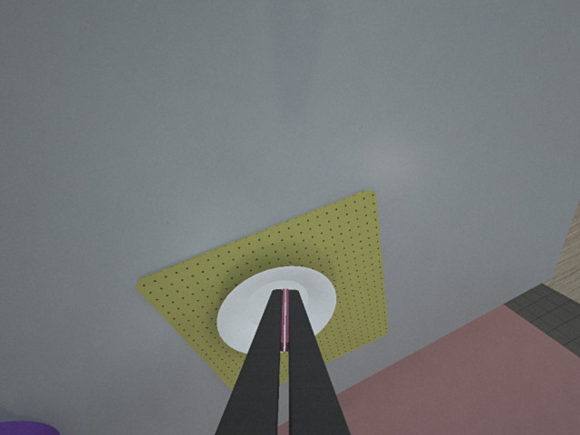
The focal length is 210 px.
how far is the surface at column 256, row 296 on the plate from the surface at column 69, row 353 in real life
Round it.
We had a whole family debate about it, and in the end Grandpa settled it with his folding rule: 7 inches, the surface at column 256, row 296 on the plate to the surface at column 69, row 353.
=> 7 inches
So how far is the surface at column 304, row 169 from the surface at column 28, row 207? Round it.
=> 8 inches
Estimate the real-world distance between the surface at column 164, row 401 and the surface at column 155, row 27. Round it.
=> 15 inches
